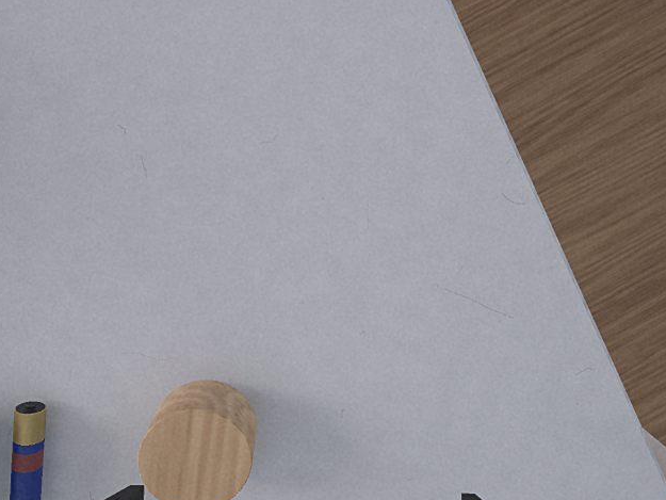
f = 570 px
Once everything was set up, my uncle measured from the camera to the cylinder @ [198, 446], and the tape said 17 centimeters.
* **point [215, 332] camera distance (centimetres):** 18.6
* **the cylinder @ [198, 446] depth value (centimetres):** 17
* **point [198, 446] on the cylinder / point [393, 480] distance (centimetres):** 7.3
